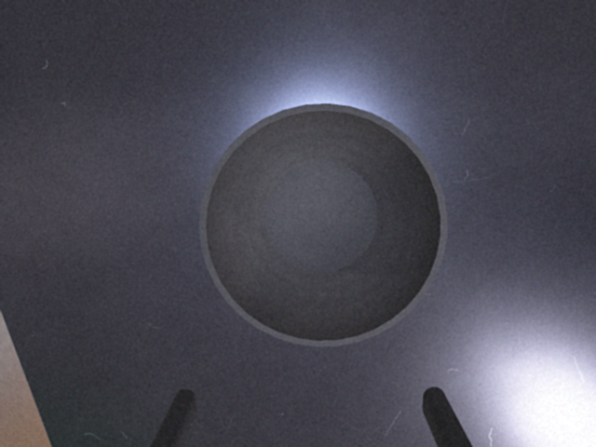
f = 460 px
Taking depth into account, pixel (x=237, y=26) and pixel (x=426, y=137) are 10.9 cm apart.
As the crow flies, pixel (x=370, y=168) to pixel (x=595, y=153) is 11.3 cm.
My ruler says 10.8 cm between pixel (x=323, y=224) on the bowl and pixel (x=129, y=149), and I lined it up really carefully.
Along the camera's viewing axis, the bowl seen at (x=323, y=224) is 23.6 cm out.
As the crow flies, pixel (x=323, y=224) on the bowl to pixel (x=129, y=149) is 10.8 cm.
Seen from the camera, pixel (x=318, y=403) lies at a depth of 25.9 cm.
